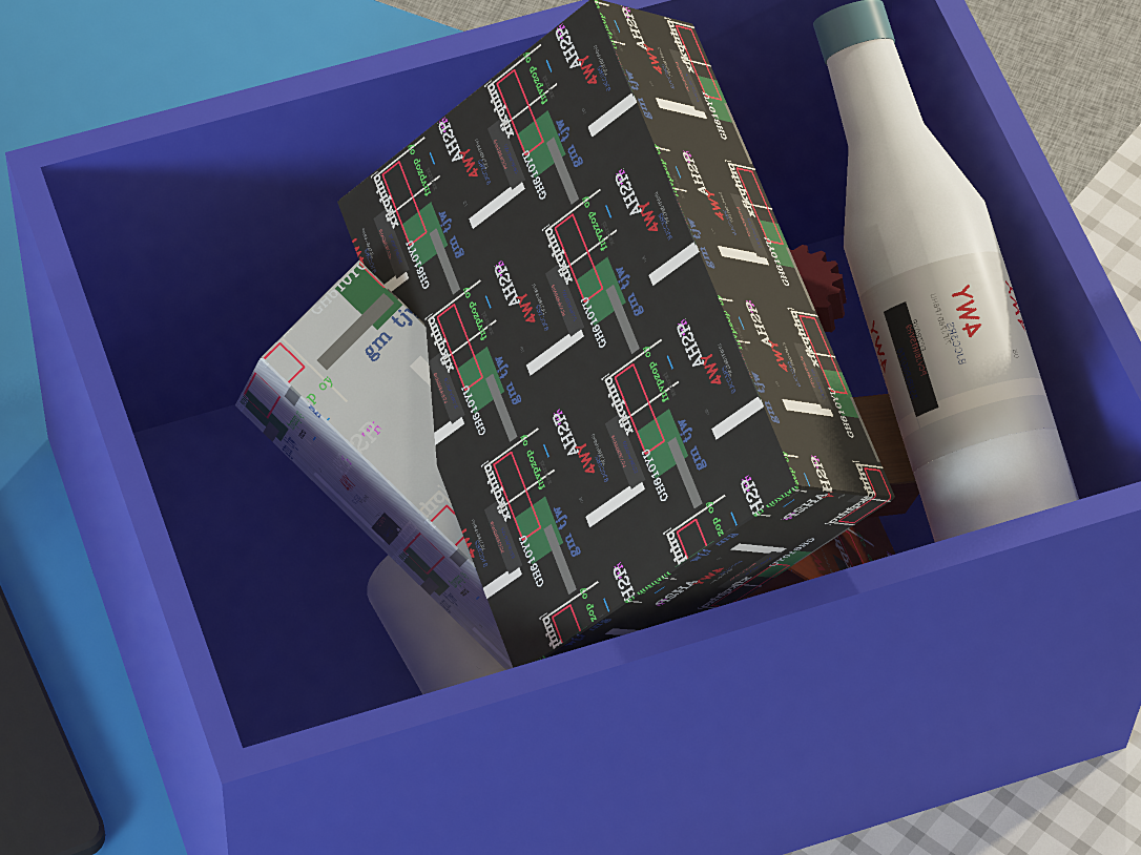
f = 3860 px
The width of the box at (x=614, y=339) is 0.15 metres.
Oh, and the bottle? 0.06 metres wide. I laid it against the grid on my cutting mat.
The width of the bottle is 0.06 metres.
